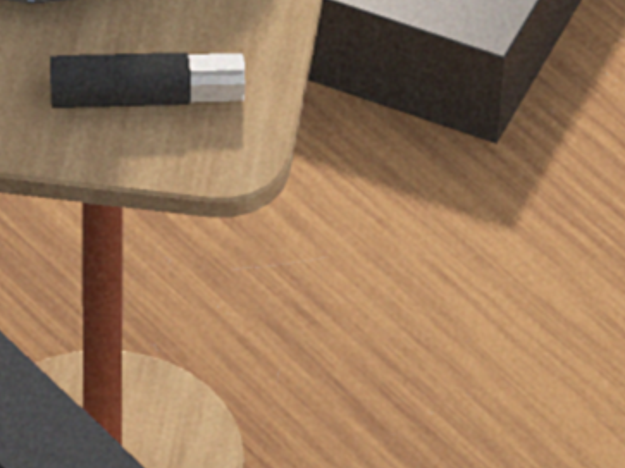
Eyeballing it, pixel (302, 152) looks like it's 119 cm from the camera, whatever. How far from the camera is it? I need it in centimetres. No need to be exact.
158 cm.

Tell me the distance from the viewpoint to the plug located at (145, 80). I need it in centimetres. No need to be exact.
125 cm.

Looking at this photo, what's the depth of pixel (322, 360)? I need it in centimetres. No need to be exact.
152 cm.

